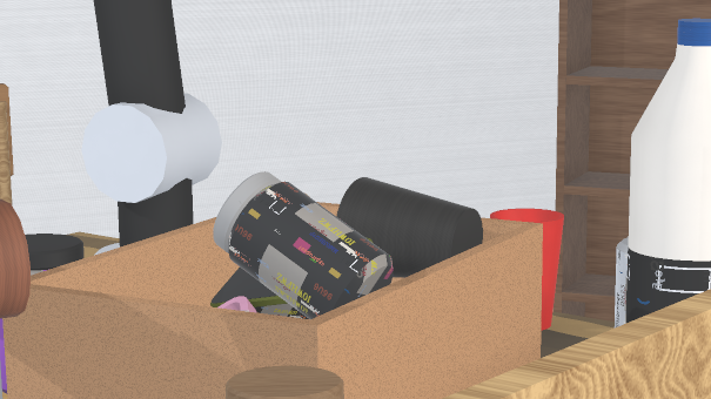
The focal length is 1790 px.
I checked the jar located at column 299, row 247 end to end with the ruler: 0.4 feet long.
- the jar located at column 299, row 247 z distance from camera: 4.1 feet
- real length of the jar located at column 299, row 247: 0.4 feet
